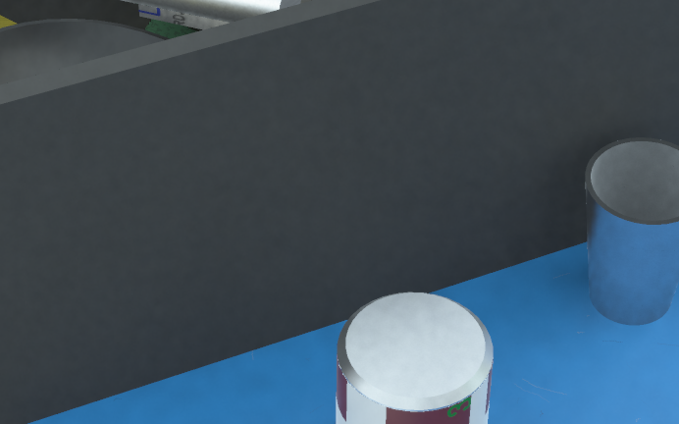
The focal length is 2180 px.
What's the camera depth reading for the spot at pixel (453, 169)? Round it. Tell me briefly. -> It's about 114 cm away.
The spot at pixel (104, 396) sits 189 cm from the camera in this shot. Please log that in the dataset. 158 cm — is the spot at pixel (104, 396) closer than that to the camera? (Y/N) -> N
